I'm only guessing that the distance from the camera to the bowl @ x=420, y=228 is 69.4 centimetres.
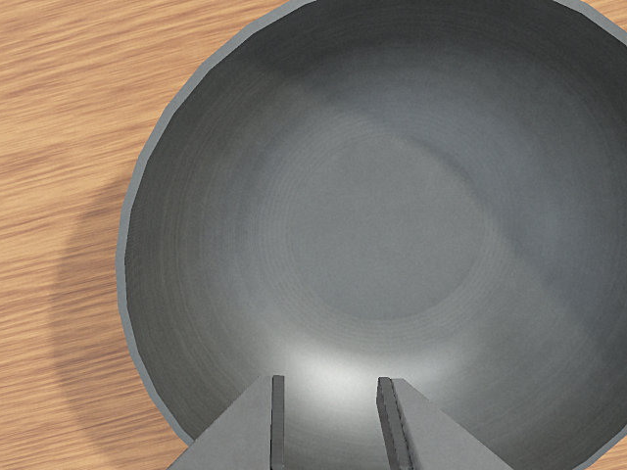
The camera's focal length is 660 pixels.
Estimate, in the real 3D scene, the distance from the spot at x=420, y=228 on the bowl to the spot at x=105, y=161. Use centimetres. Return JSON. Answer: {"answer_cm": 13.2}
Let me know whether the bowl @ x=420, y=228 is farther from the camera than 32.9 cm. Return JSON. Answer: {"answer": false}
